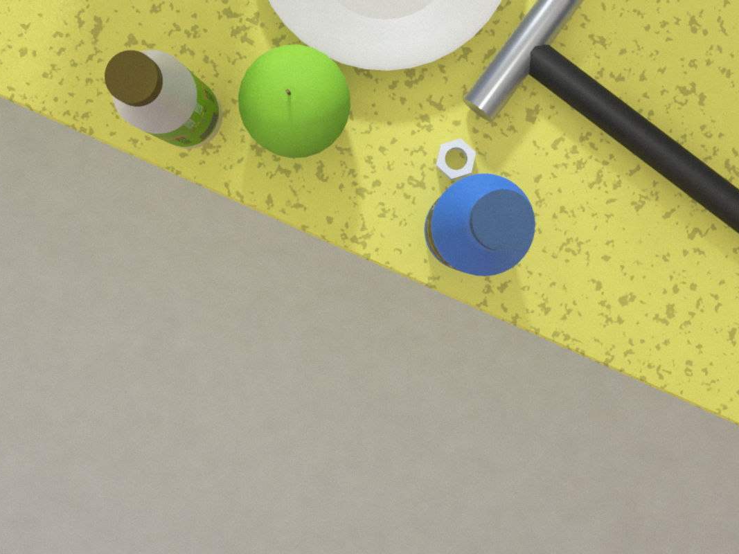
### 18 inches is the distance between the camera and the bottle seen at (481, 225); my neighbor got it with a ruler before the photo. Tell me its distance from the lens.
It's 18 inches away.

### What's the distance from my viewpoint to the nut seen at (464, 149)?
The camera is 26.6 inches from the nut seen at (464, 149).

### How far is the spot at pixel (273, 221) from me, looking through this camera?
That's 52.6 inches.

